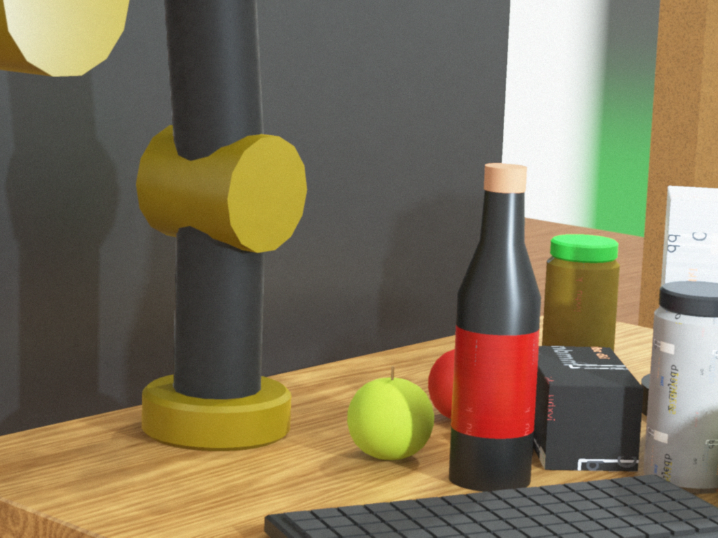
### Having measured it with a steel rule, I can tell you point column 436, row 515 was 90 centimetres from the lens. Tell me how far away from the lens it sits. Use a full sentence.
In camera coordinates, point column 436, row 515 has a depth of 90 centimetres.

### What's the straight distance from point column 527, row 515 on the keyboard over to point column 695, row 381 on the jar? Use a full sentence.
Going straight from point column 527, row 515 on the keyboard to point column 695, row 381 on the jar covers 14 centimetres.

